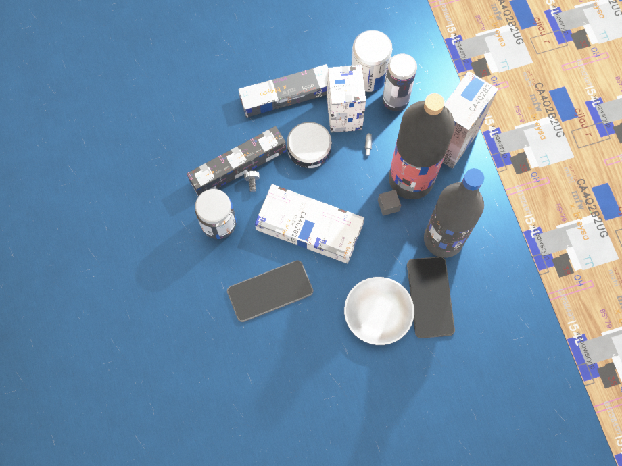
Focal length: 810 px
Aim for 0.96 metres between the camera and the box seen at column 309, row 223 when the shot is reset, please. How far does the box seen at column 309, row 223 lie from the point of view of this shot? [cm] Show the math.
Real span ≈ 9.2 cm
Endpoints: (300, 246), (317, 200)
Apparent span = √((317 − 300)² + (246 − 200)²) = 49 px
Depth = focal length × real span / apparent span = 810 × 9.2 / 49 = 152.1 cm
